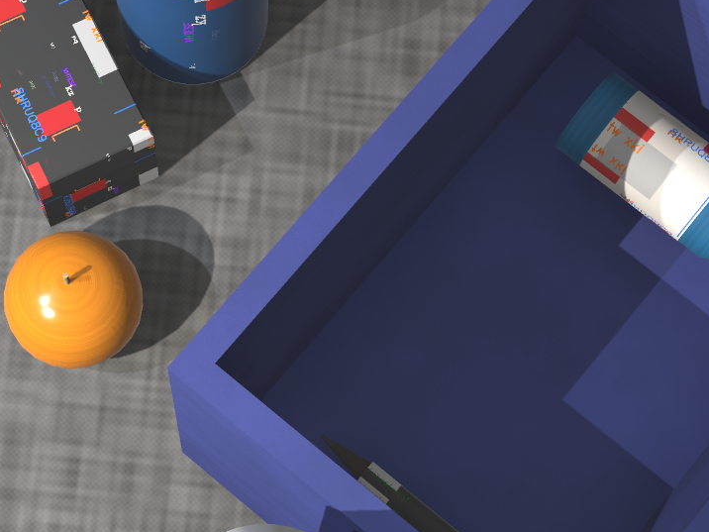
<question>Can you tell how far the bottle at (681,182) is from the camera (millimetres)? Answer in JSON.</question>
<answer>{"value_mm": 842}</answer>
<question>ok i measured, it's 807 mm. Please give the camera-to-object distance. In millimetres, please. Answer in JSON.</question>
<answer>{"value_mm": 807}</answer>
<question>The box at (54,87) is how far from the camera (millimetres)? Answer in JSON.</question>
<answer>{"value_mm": 792}</answer>
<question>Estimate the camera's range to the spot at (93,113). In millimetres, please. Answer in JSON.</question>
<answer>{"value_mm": 789}</answer>
